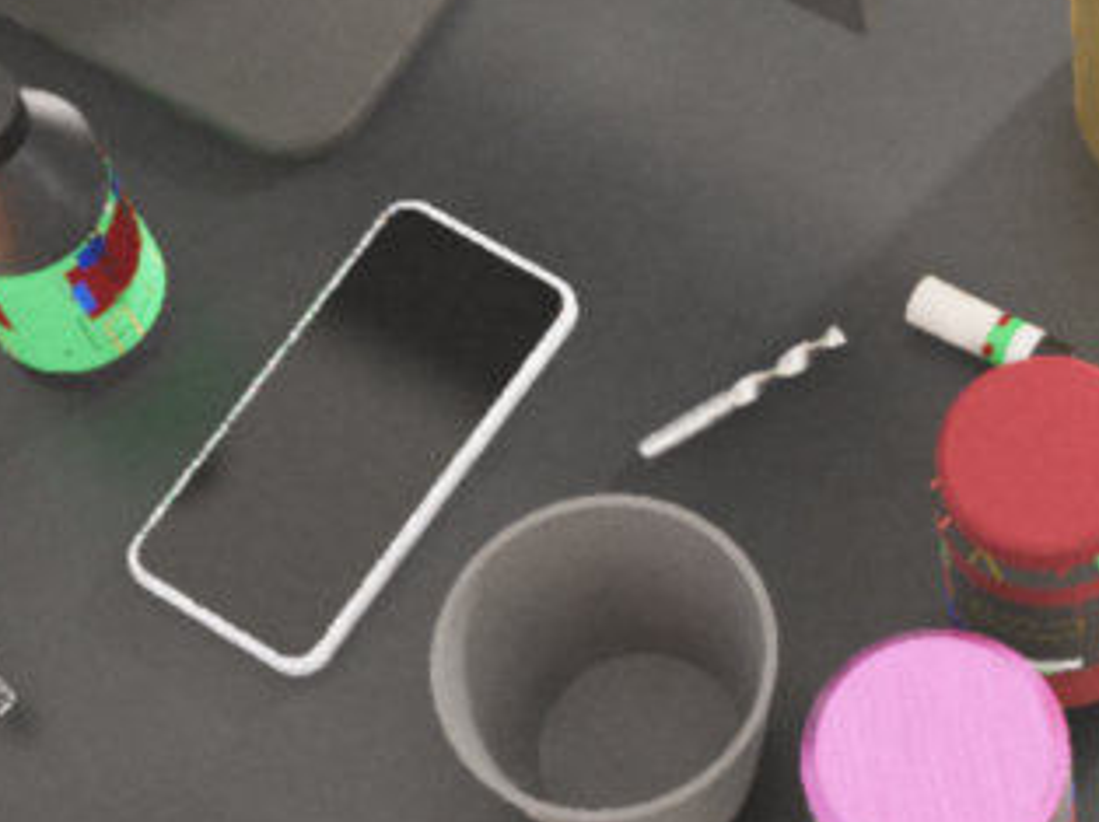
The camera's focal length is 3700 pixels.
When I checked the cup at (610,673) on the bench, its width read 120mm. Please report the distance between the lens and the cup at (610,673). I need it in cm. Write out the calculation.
True size = 12.0 cm (given)
Opposite edges: (465, 566), (754, 759)
Size in the image = sqrt((754 - 465)^2 + (759 - 566)^2) = 348 px
Distance from the camera = focal length * true size / size in the image = 3700 * 12.0 / 348 = 127.6 cm
